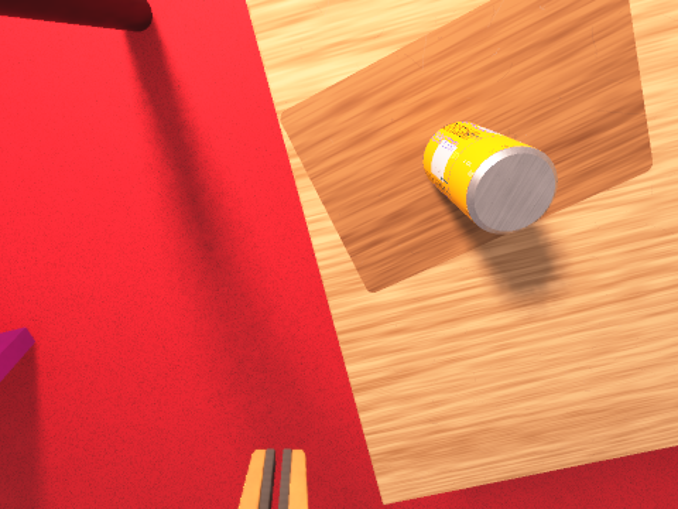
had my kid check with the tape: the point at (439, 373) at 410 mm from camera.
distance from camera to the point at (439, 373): 410 mm.
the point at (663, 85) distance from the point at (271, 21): 273 mm.
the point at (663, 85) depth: 316 mm.
